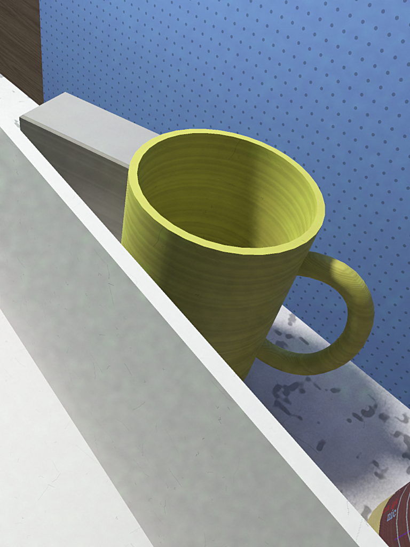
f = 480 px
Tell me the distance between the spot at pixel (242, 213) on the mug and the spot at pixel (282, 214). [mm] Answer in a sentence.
The direct distance between the spot at pixel (242, 213) on the mug and the spot at pixel (282, 214) works out to 23 mm.

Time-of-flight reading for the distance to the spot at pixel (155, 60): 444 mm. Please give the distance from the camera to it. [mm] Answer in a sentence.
Along the camera's viewing axis, the spot at pixel (155, 60) is 444 mm out.

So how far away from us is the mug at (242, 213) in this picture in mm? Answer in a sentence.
The mug at (242, 213) sits 223 mm from the camera.

